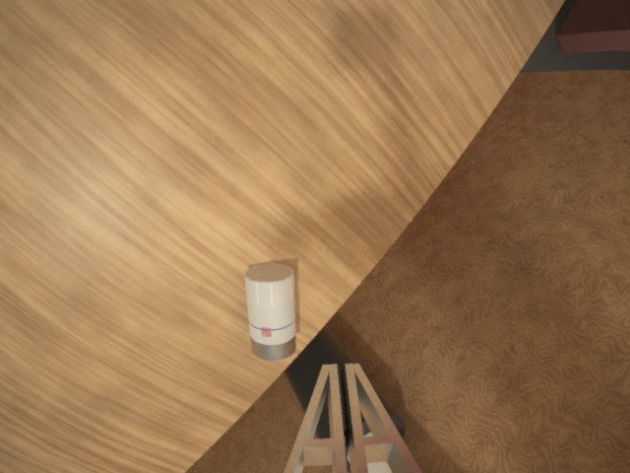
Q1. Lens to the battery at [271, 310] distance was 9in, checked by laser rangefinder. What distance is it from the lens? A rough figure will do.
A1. 9in

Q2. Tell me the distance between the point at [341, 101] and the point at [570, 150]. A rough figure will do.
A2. 16in

